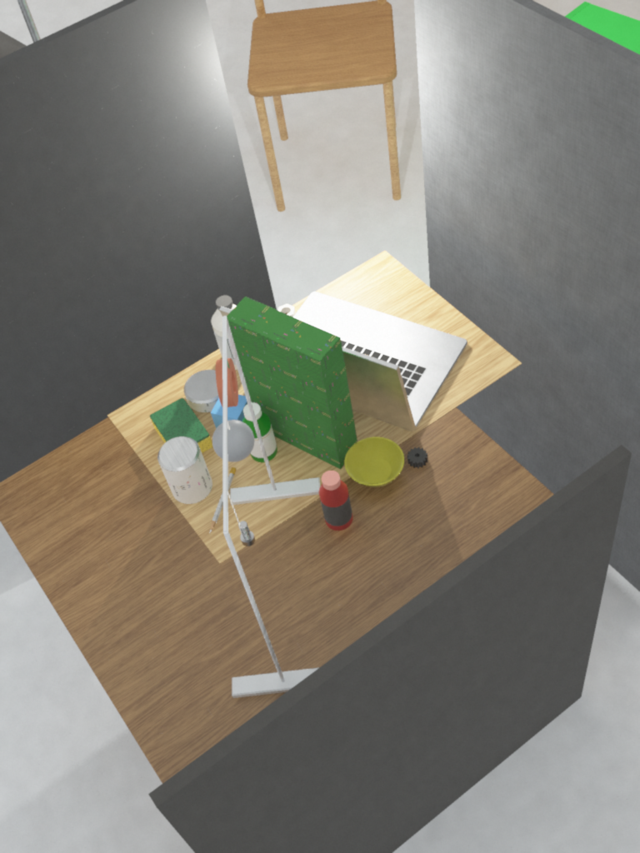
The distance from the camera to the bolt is 1.31 m.
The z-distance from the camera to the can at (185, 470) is 1.67 m.
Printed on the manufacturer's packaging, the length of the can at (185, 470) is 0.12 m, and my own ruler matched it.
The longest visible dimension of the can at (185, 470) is 0.12 m.
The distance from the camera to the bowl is 1.69 m.
